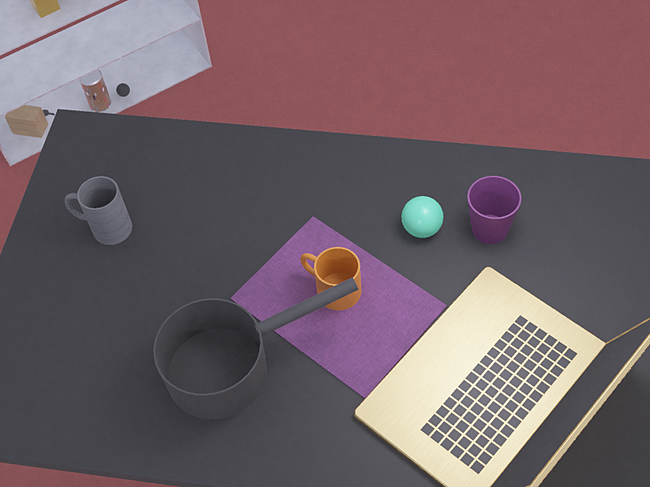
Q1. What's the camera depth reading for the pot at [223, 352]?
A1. 5.5ft

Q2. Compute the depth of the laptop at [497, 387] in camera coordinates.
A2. 5.2ft

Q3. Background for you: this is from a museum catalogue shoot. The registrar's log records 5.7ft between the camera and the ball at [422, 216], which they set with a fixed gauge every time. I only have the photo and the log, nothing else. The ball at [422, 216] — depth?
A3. 5.7ft

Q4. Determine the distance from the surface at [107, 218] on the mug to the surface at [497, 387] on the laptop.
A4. 2.4ft

